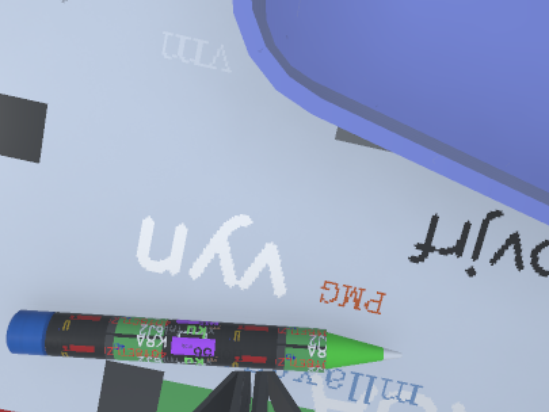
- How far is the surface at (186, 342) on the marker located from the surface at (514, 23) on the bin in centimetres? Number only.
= 13.1
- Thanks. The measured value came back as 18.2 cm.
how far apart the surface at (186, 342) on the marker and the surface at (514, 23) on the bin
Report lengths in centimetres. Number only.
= 18.2
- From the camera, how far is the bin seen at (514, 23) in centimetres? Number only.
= 21.6
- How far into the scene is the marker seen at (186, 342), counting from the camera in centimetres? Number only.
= 24.3
